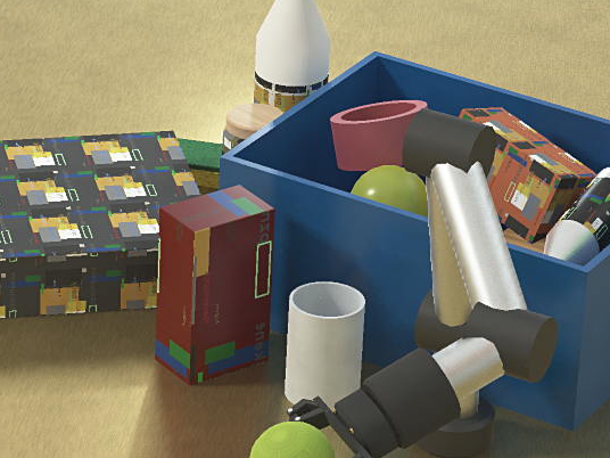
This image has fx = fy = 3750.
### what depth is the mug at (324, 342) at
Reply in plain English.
Seen from the camera, the mug at (324, 342) lies at a depth of 3.5 m.

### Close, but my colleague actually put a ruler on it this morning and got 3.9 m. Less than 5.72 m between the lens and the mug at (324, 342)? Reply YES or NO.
YES

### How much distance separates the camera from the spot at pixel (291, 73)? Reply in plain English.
The camera sees the spot at pixel (291, 73) at a depth of 4.24 m.

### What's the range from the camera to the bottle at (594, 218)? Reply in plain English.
The distance from the camera to the bottle at (594, 218) is 3.99 m.

